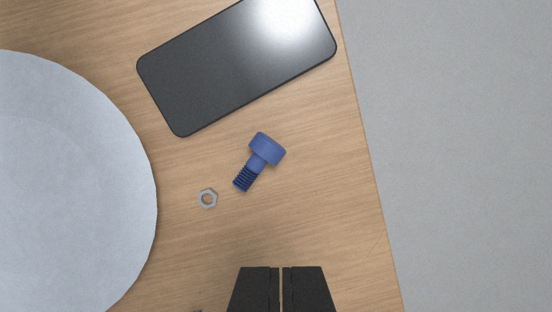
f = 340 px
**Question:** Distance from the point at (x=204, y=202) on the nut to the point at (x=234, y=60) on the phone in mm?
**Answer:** It's about 127 millimeters.

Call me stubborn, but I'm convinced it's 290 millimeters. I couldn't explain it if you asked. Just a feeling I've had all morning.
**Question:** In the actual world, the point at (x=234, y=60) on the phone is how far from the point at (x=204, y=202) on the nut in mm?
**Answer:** Around 127 millimeters, point to point.

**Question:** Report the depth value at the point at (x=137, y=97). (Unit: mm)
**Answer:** 299 millimeters from the camera.

